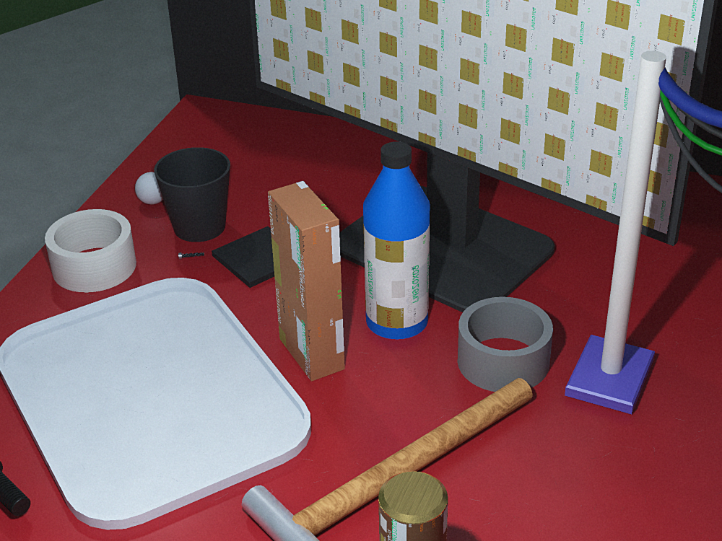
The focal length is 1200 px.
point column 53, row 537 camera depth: 1065 millimetres.
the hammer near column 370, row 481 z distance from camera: 1078 millimetres.
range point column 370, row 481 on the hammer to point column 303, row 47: 541 millimetres.
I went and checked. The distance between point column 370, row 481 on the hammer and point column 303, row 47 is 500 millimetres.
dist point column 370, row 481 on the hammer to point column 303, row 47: 500 millimetres.
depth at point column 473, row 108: 1163 millimetres.
